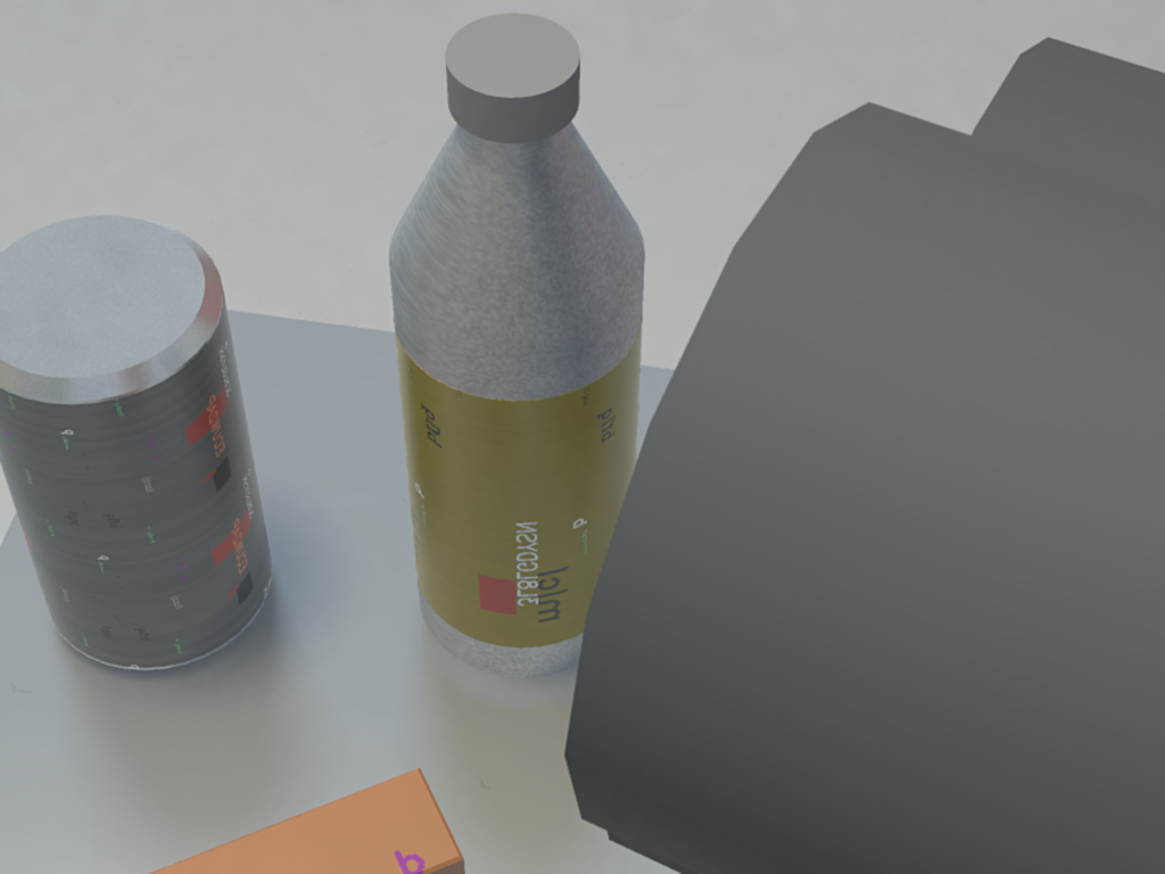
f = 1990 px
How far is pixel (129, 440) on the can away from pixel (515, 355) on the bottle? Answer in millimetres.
Approx. 102 millimetres.
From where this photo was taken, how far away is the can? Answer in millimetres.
Approx. 496 millimetres.
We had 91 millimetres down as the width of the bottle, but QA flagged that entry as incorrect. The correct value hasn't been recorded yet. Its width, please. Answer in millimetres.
Approx. 61 millimetres.
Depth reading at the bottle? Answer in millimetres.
Approx. 471 millimetres.
